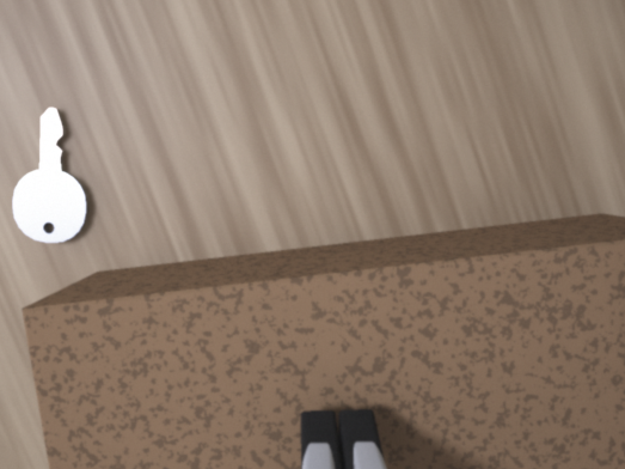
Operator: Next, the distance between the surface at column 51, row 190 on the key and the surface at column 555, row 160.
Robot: 168 millimetres.
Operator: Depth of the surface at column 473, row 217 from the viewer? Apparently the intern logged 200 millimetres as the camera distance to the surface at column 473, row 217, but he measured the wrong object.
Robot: 202 millimetres.
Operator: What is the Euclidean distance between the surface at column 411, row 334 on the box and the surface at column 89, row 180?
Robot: 121 millimetres.
